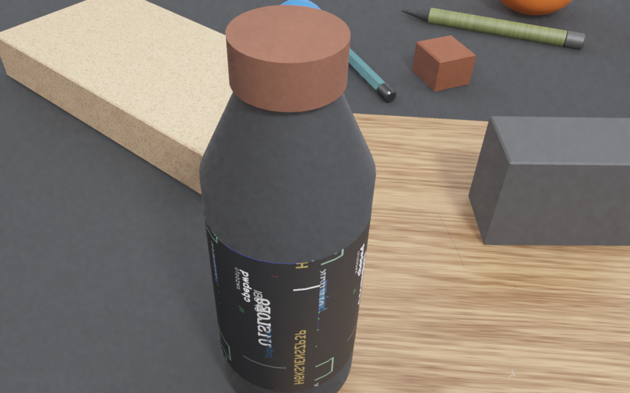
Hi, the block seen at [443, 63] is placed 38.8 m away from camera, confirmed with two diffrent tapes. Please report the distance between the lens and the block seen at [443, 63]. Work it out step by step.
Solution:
38.8 m can't be right, so I'll go by the picture.
Physical size ≈ 4.1 cm
Opposite edges: (412, 69), (475, 57)
Apparent size = √((475 - 412)² + (69 - 57)²) = 64 px
Focal length ≈ 600 px
Depth = focal length · physical size / apparent size = 600 · 4.1 / 64 = 38.4 cm
